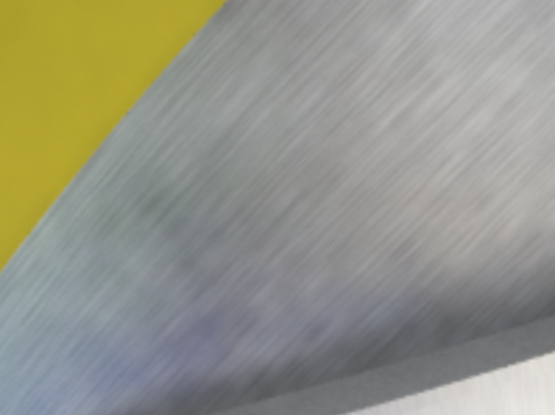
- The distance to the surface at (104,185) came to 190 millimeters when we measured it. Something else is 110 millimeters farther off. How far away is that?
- It works out to 300 millimeters.
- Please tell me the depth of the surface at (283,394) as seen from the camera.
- In camera coordinates, the surface at (283,394) has a depth of 213 millimeters.
